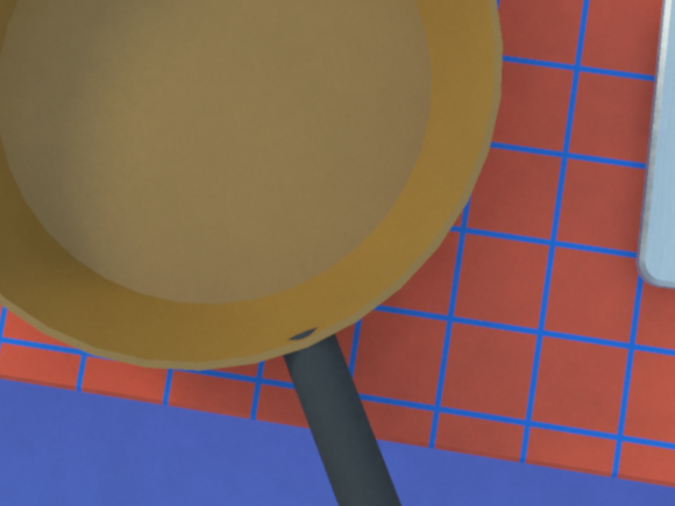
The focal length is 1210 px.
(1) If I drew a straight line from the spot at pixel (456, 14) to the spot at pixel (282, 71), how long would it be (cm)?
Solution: A string stretched from the spot at pixel (456, 14) to the spot at pixel (282, 71) would measure 7.8 centimetres.
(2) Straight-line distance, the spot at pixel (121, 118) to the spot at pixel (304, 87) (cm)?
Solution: Measured in 3D, the distance from the spot at pixel (121, 118) to the spot at pixel (304, 87) is 7.9 centimetres.
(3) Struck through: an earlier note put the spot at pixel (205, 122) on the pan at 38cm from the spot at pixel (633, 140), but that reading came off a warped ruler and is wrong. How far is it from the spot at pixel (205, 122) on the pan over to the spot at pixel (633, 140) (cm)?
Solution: The spot at pixel (205, 122) on the pan and the spot at pixel (633, 140) are 17.9 centimetres apart.
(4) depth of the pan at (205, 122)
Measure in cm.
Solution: The pan at (205, 122) sits 51 centimetres from the camera.
